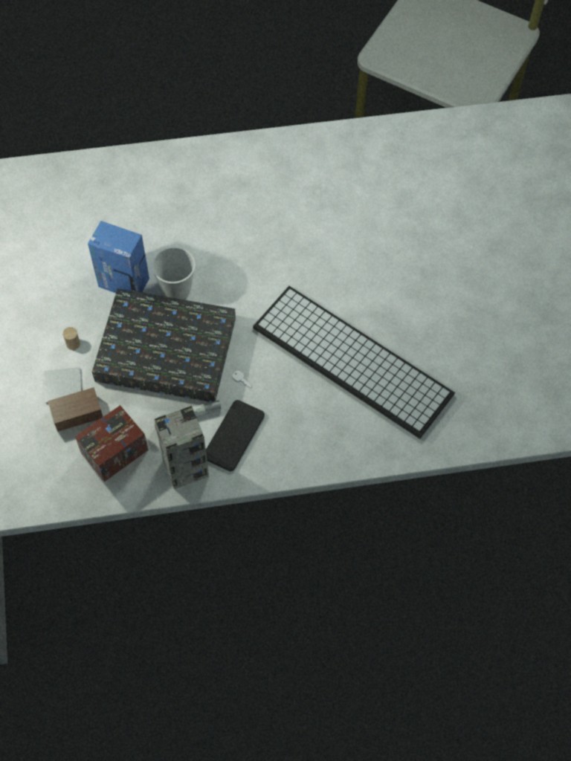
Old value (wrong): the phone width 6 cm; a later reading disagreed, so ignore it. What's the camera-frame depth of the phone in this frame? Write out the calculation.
Actual size: about 7.1 cm
Edge pixels: (219, 426), (249, 443)
Apparent size = sqrt((249 - 219)^2 + (443 - 426)^2) = 34 px
Focal length: about 1150 px
Distance = focal length * actual size / apparent size = 1150 * 7.1 / 34 = 240.1 cm
